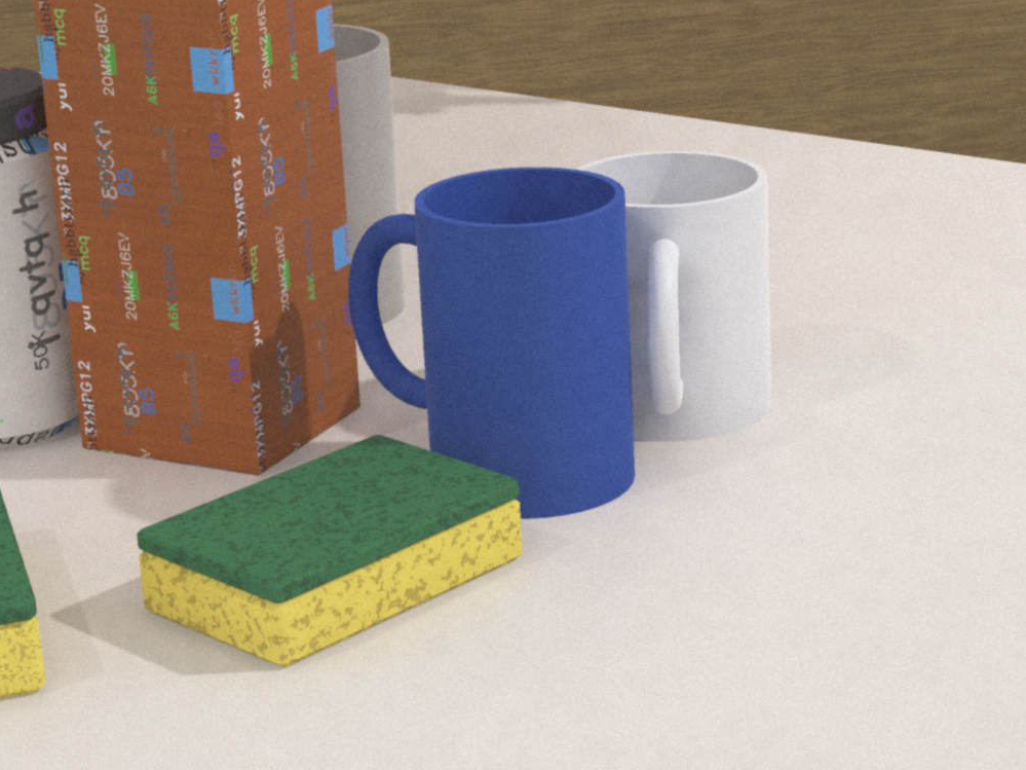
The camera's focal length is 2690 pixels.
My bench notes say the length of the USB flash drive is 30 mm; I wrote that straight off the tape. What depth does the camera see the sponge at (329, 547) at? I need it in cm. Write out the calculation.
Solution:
True size ≈ 11.3 cm
Edge pixels: (164, 617), (512, 477)
Size in pixels = √((512 − 164)² + (617 − 477)²) = 375 px
Depth = focal length × true size ÷ size in pixels = 2690 × 11.3 ÷ 375 = 81.1 cm
